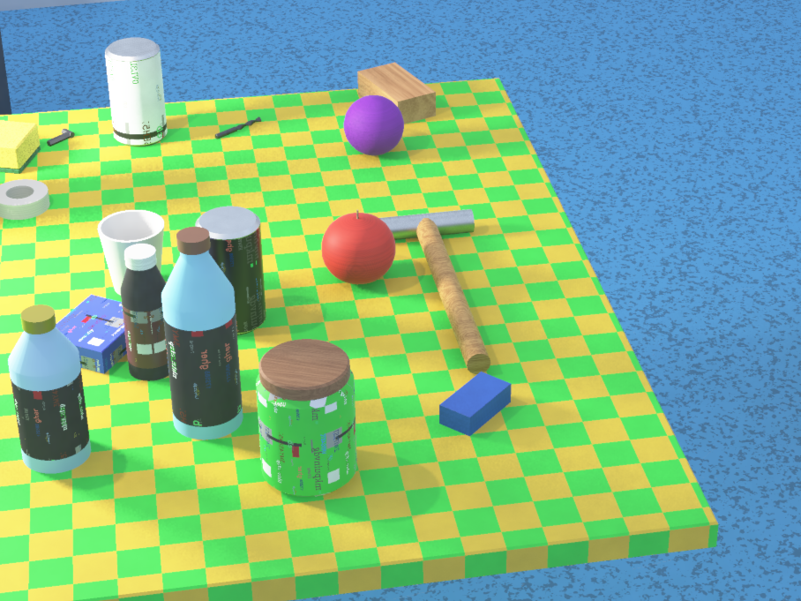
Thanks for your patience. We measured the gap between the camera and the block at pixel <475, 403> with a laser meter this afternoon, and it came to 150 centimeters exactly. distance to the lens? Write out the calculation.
Depth = 150.0 cm (given)
No estimate is needed, so the answer is 150.0 cm.
